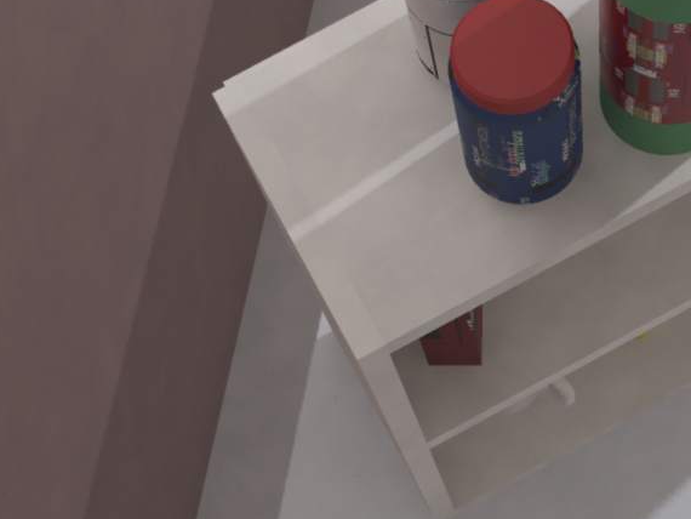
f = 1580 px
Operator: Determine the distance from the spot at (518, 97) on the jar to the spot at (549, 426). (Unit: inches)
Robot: About 23 in.
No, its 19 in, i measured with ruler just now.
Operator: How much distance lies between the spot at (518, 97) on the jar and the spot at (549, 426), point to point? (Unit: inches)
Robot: 19 in.
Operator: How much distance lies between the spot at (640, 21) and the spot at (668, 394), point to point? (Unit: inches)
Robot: About 20 in.
